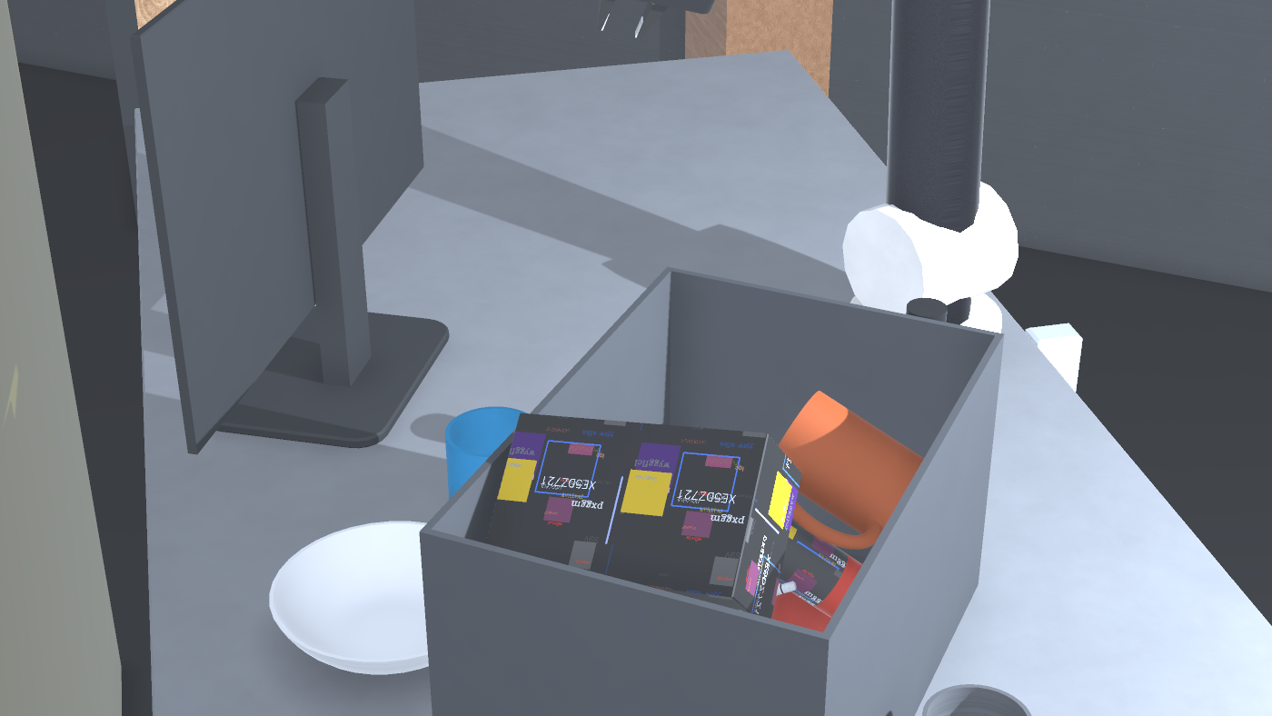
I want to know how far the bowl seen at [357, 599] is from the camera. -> Relative to the camera, the bowl seen at [357, 599] sits at a depth of 1470 mm.
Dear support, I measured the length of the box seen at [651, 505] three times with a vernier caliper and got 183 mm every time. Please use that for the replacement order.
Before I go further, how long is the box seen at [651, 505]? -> Along its longest axis, the box seen at [651, 505] measures 183 mm.
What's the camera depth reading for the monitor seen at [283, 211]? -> In camera coordinates, the monitor seen at [283, 211] has a depth of 1604 mm.
